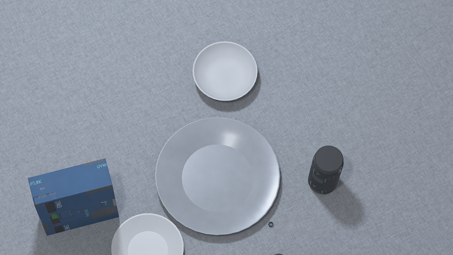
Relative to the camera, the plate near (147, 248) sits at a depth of 2.49 metres.
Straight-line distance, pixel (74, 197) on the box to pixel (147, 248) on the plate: 0.23 metres.
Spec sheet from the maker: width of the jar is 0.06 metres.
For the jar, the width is 0.06 metres.
